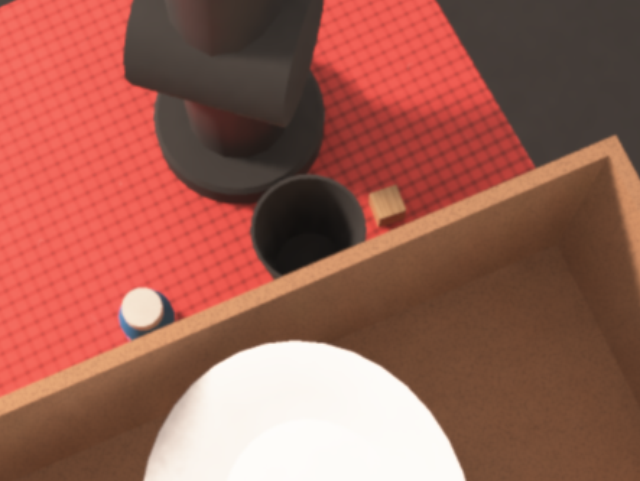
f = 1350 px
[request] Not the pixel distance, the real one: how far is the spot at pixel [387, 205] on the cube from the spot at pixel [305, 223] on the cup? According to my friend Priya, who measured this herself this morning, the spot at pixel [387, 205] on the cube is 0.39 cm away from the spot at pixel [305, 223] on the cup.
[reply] About 7 cm, going by the photo. Is 0.39 cm a typo?
